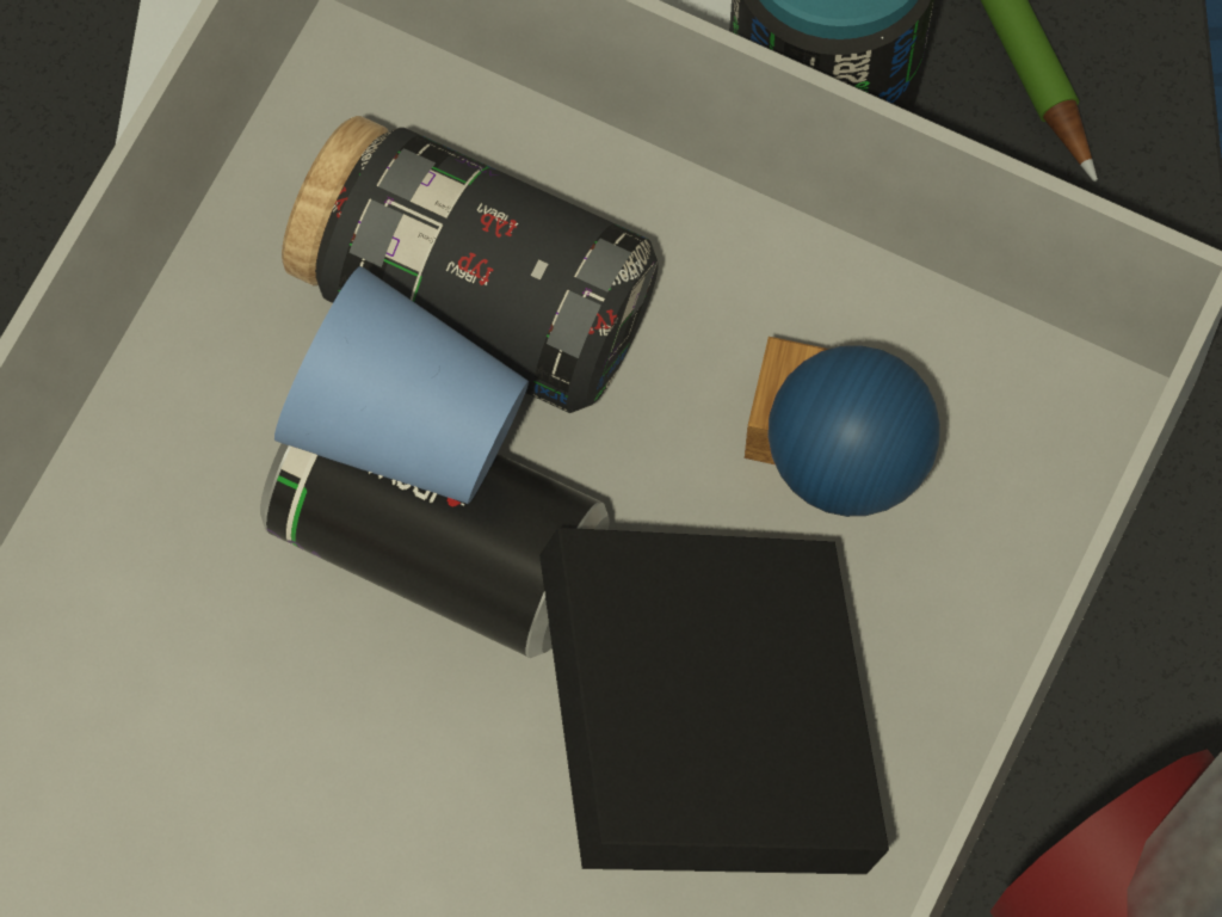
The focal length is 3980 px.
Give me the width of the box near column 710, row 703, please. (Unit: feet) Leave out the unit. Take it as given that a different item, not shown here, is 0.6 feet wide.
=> 0.4
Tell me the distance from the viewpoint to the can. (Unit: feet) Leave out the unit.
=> 4.9
